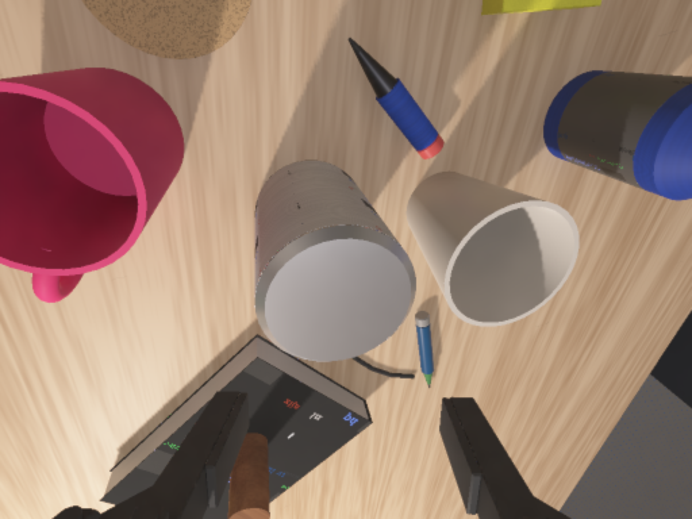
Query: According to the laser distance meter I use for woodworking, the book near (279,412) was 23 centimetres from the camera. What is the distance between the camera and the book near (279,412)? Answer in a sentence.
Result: The stated value is 23 centimetres.
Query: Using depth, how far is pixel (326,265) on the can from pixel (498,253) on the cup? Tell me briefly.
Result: 11.1 centimetres
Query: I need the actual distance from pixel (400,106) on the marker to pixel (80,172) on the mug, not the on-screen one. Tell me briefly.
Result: Straight line: 13.9 centimetres.
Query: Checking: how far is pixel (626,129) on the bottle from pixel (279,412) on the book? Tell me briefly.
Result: Straight line: 22.7 centimetres.
